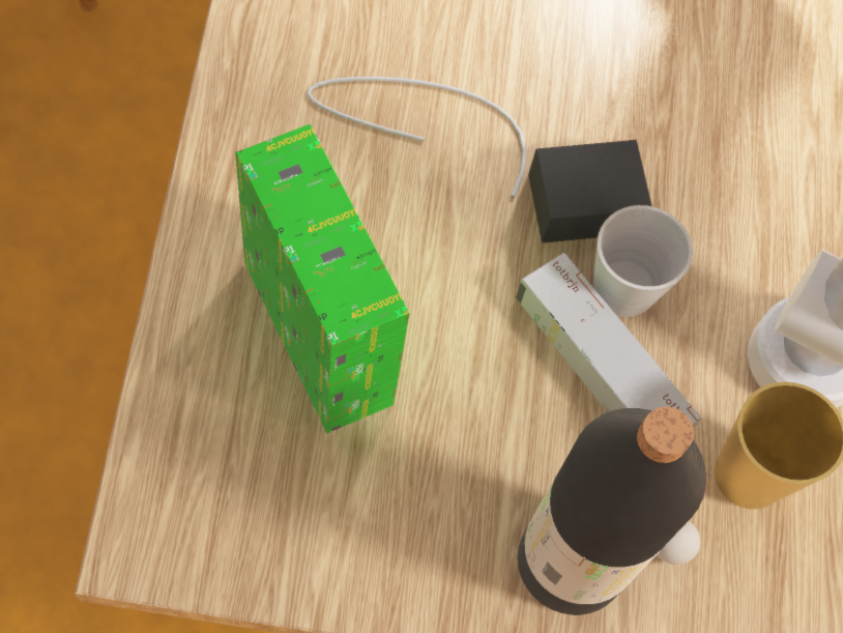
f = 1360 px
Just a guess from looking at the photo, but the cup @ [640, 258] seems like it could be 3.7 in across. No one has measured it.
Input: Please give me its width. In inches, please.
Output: 3.5 in
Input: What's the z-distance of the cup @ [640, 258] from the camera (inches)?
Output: 46.5 in
